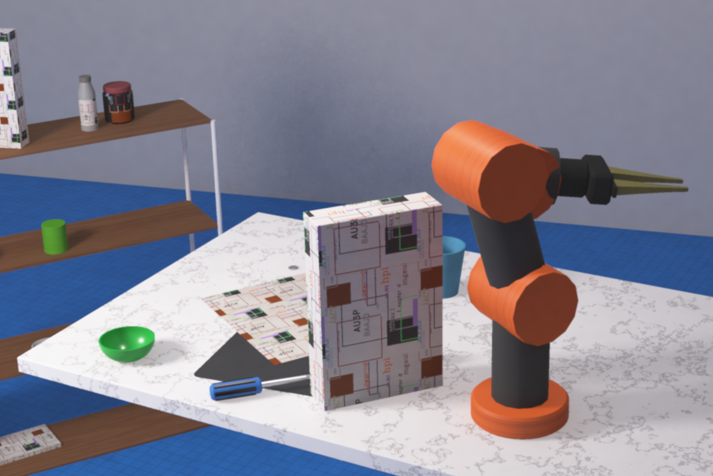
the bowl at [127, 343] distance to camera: 2.3 m.
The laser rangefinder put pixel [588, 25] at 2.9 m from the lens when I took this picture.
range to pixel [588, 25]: 2.9 m.
